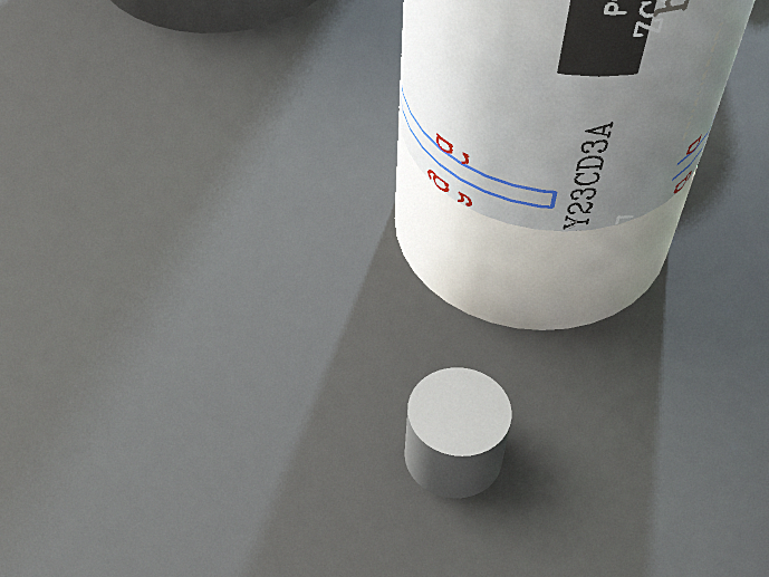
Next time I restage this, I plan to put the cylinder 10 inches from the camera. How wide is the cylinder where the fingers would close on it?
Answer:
0.9 inches
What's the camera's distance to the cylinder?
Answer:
10.5 inches
